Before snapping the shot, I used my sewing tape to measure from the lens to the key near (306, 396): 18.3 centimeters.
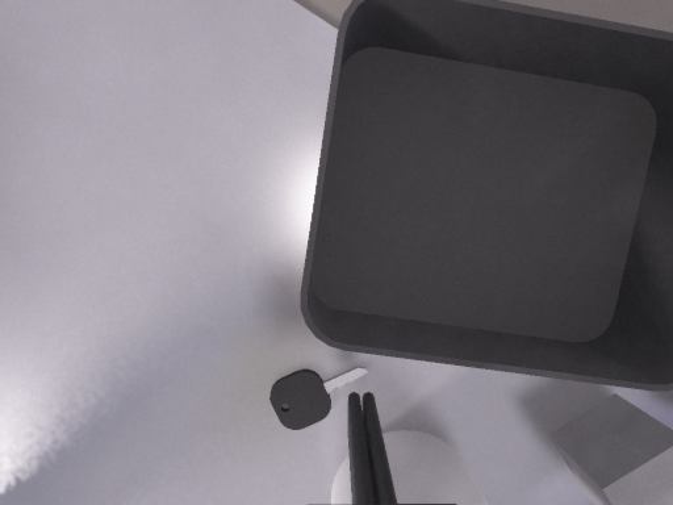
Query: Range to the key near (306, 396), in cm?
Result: 18.3 centimeters
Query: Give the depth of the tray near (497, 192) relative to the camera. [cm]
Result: approx. 17.6 centimeters
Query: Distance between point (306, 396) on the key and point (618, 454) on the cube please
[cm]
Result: approx. 13.2 centimeters
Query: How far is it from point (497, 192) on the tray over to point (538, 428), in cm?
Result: approx. 11.5 centimeters
